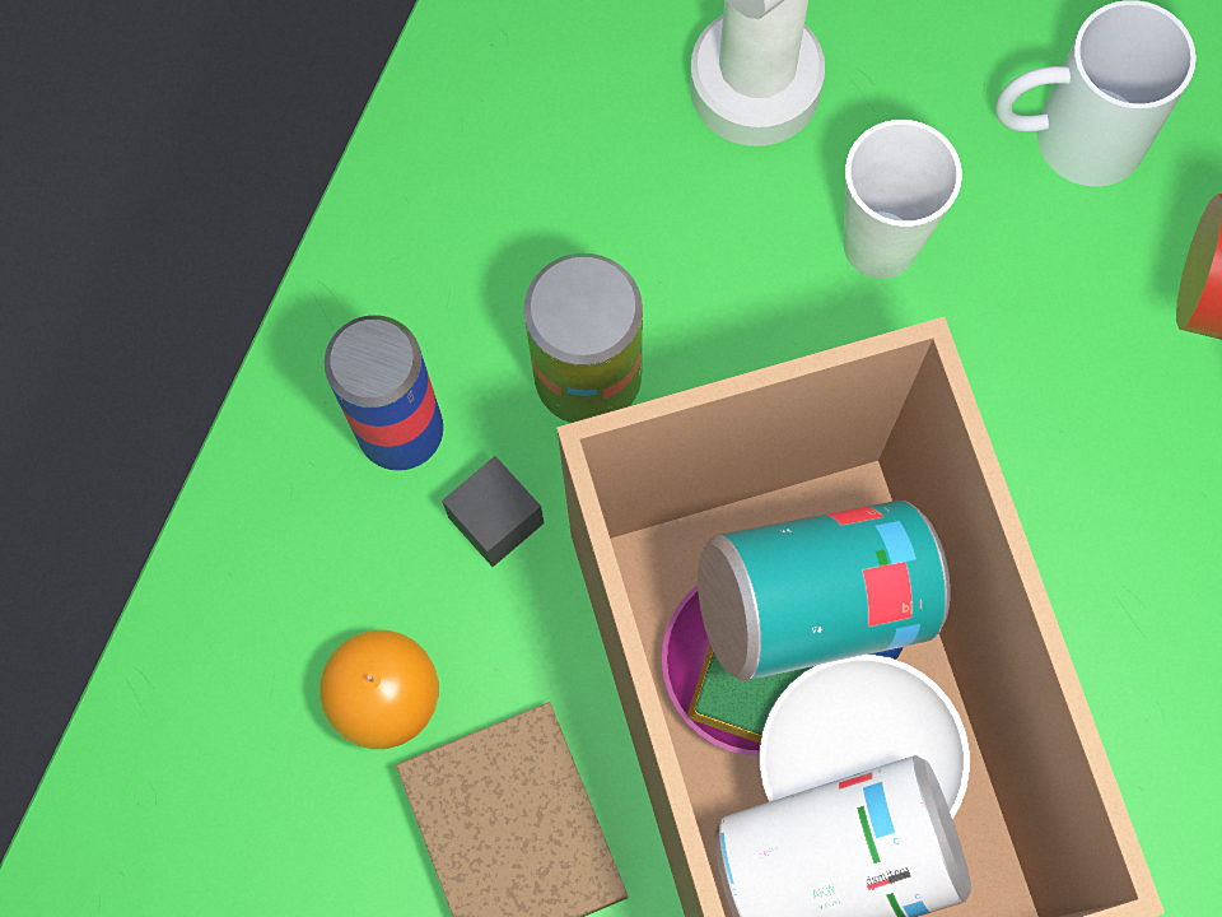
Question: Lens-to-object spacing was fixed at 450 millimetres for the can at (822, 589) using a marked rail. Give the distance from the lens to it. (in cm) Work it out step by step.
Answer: Depth ≈ 45.0 cm (given)
No estimate is needed, so the answer is 45.0 cm.
